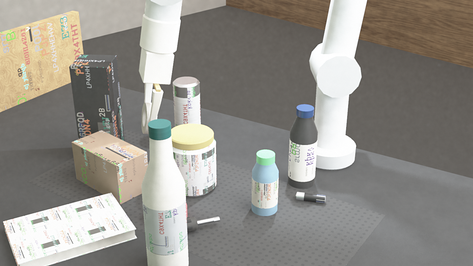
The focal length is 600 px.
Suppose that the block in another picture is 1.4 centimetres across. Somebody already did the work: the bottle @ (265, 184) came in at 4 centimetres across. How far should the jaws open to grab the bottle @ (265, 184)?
4 centimetres

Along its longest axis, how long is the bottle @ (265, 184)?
10.6 centimetres

